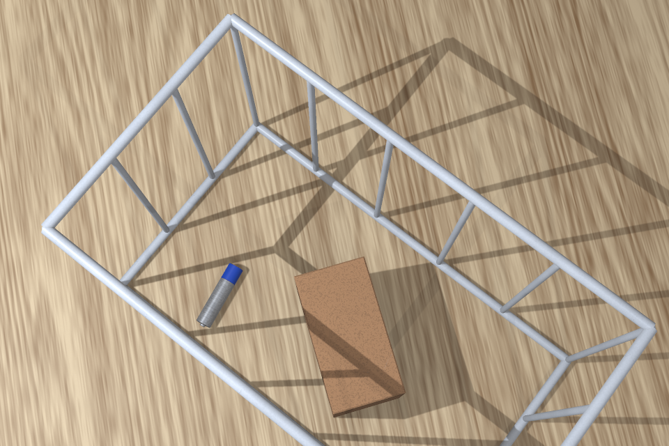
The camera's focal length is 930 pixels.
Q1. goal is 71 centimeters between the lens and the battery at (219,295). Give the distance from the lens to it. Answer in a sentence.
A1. The z-distance from the camera to the battery at (219,295) is 61.2 centimeters.

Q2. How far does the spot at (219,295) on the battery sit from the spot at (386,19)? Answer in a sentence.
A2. As the crow flies, the spot at (219,295) on the battery to the spot at (386,19) is 23.2 centimeters.

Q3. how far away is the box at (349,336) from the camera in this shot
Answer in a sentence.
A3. Measured from the camera, the box at (349,336) is 55.3 centimeters away.

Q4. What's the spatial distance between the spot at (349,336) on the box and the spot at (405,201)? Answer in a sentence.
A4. In the real scene, the spot at (349,336) on the box and the spot at (405,201) are separated by 12.5 centimeters, point to point.

